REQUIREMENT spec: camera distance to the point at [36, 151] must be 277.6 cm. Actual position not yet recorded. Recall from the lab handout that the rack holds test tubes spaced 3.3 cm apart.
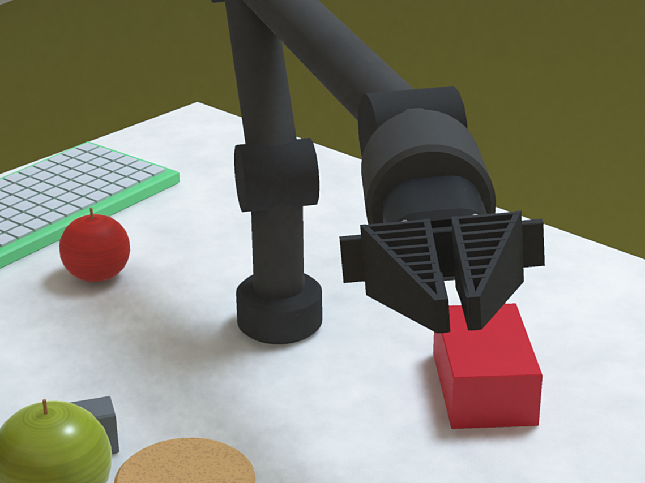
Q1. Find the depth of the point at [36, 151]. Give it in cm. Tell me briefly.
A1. About 336.4 centimeters from the camera.

